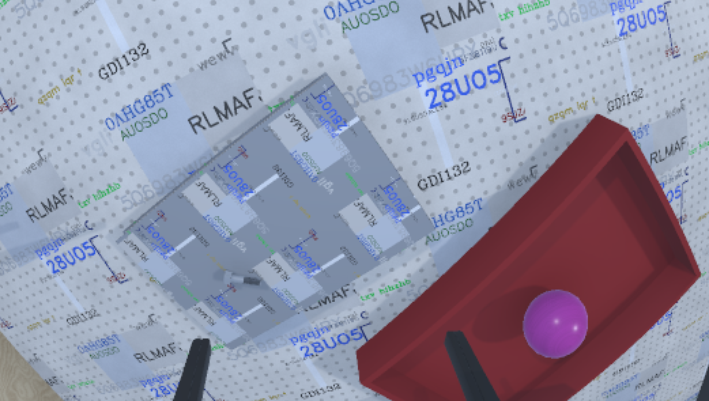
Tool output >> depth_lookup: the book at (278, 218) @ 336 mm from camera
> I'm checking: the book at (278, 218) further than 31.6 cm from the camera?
yes
